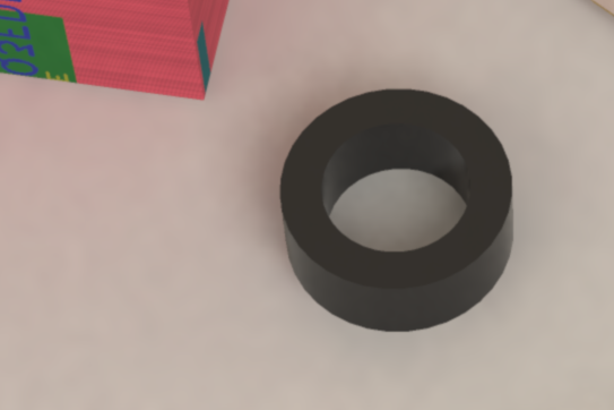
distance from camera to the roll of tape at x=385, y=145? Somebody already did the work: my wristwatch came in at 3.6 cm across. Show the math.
Real size ≈ 4.9 cm
Endpoints: (282, 210), (512, 210)
Size in pixels = 512 - 282 = 230 px
Focal length ≈ 3460 px
Distance from the camera = focal length · real size / size in pixels = 3460 · 4.9 / 230 = 73.7 cm
